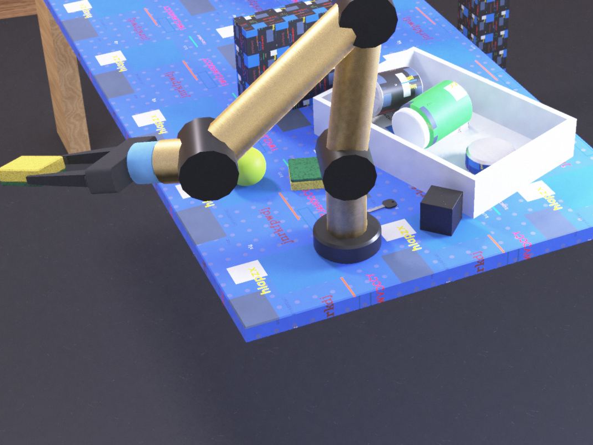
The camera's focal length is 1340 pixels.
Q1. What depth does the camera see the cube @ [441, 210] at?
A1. 212 cm

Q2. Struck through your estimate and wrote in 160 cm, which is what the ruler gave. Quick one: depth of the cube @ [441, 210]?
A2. 160 cm

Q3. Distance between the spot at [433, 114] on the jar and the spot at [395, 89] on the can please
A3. 8 cm

